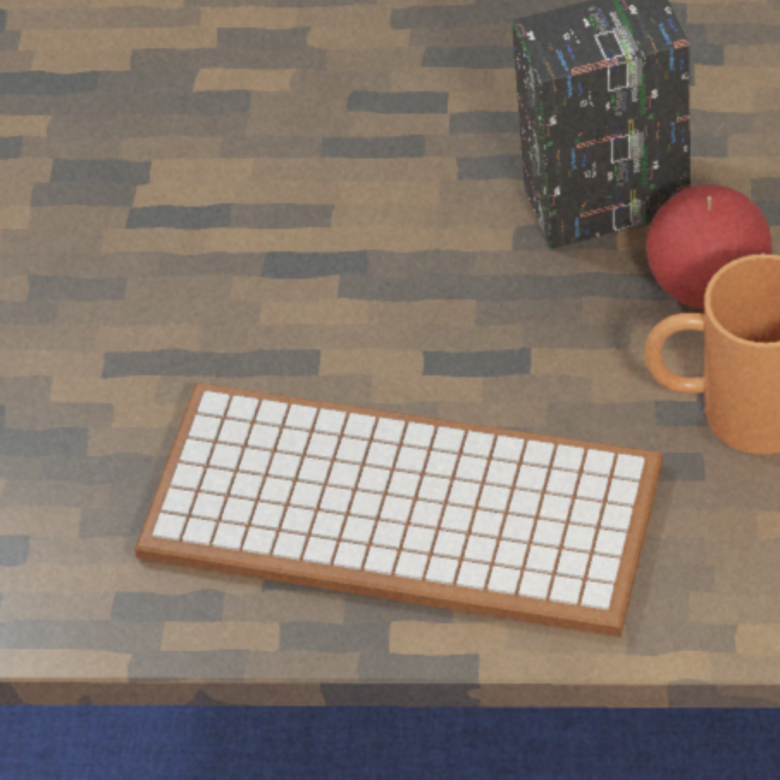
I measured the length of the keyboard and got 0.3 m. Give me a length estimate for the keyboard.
0.3 m end to end.
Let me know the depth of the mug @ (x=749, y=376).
It's 1.7 m away.
